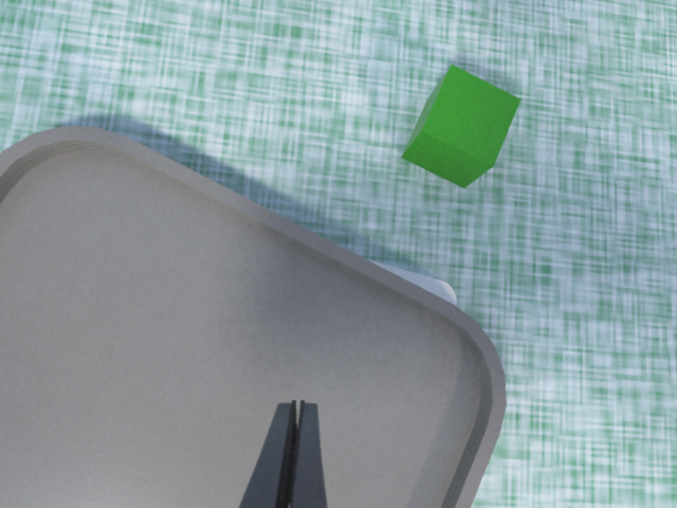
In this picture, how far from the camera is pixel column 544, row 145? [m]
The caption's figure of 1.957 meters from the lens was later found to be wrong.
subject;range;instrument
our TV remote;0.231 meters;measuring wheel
0.247 meters
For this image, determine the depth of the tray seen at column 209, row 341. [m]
0.209 meters
